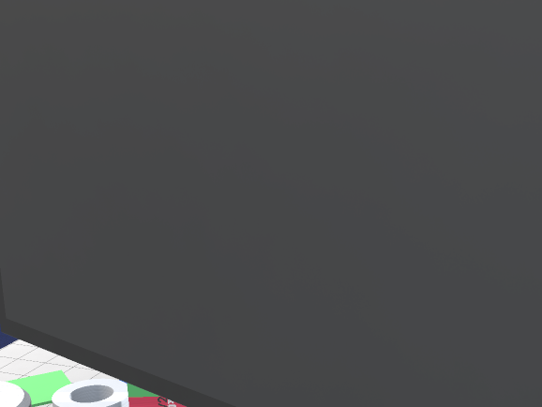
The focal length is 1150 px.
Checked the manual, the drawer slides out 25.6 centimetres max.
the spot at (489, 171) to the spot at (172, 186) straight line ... 19 centimetres
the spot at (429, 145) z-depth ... 44.1 centimetres
